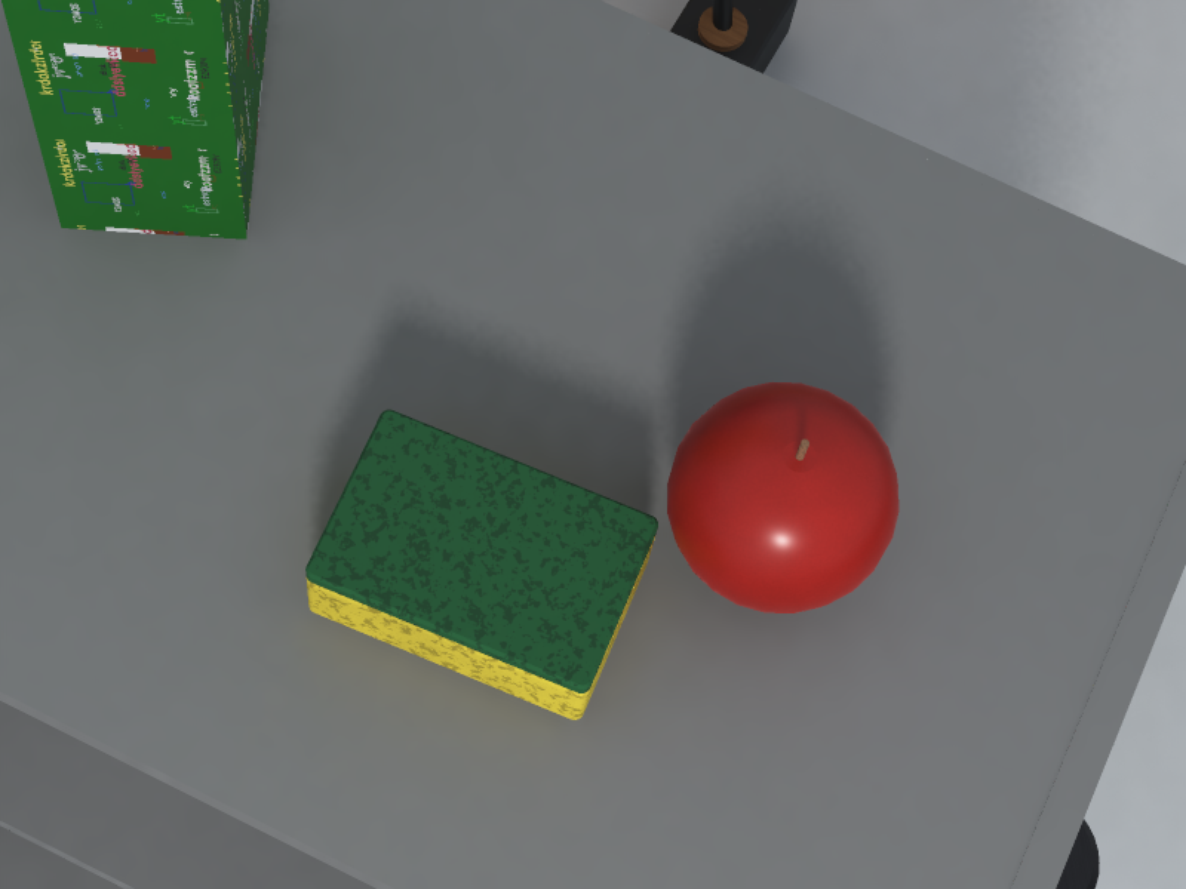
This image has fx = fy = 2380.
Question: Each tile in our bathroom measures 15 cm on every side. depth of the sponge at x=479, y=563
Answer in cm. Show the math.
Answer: True size ≈ 6.6 cm
Edge pixels: (436, 663), (519, 463)
Apparent size = √((519 - 436)² + (663 - 463)²) = 217 px
Distance from the camera = focal length × true size / apparent size = 2380 × 6.6 / 217 = 72.4 cm
